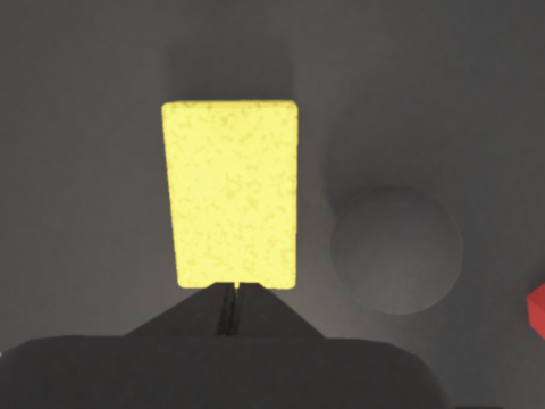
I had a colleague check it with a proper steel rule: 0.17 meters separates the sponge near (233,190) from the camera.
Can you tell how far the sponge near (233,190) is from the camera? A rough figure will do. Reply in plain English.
The distance between the lens and the sponge near (233,190) is 0.17 meters.
